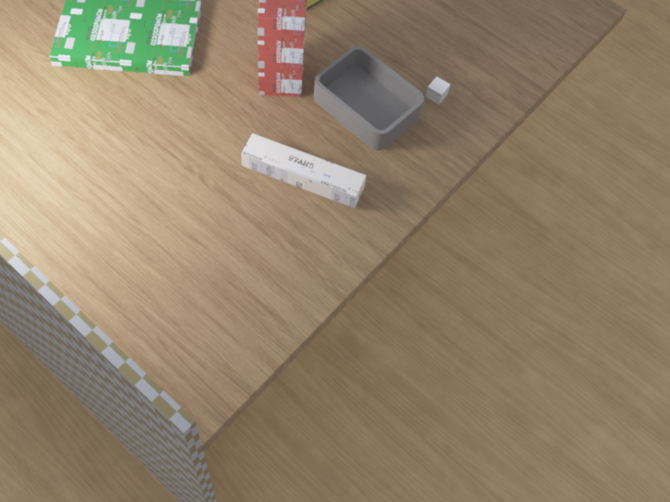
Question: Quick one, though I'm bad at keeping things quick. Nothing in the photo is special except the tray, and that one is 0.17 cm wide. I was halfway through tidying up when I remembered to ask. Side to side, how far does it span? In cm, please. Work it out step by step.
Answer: 0.17 cm can't be right, so I'll go by the picture.
Distance ≈ 146.4 cm
Opposite edges: (329, 65), (406, 129)
Size in pixels = √((406 − 329)² + (129 − 65)²) = 100 px
Focal length ≈ 870 px
True size = distance × size in pixels ÷ focal length = 146.4 × 100 ÷ 870 = 16.8 cm
